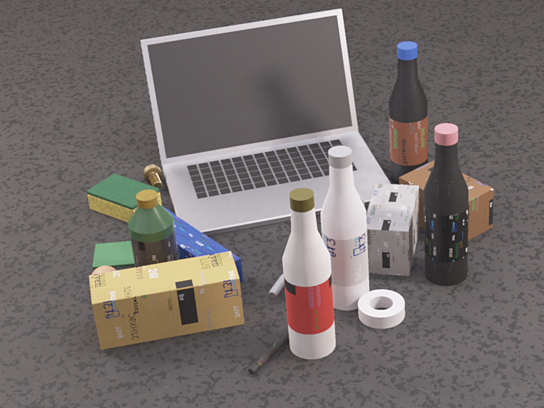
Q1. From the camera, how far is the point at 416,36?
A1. 2.35 metres.

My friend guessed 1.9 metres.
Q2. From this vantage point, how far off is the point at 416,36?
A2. 2.35 metres.

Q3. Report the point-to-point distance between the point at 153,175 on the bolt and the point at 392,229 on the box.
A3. 0.47 metres.

